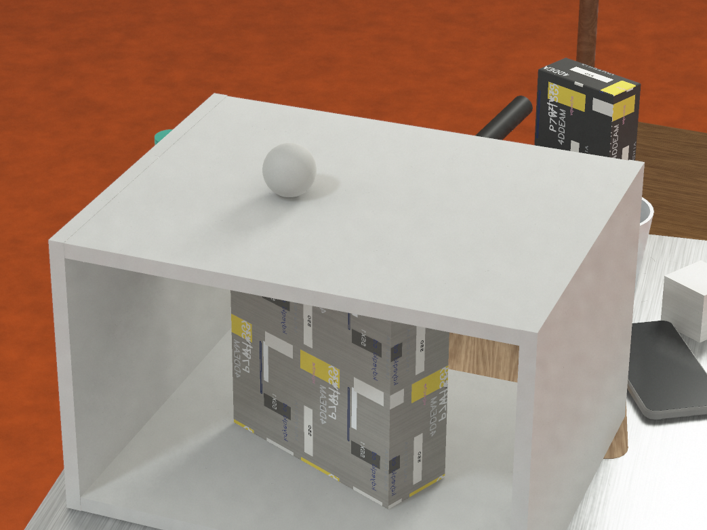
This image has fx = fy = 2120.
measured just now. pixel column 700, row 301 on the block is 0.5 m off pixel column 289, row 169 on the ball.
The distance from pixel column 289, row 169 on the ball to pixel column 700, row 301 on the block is 0.5 m.
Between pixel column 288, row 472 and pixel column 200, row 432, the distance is 0.1 m.
